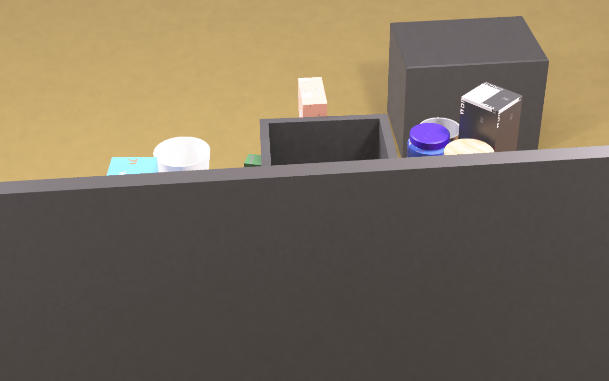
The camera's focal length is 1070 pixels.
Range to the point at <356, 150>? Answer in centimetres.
About 169.6 centimetres.
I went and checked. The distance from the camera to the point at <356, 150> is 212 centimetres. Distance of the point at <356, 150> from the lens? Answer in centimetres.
212 centimetres.
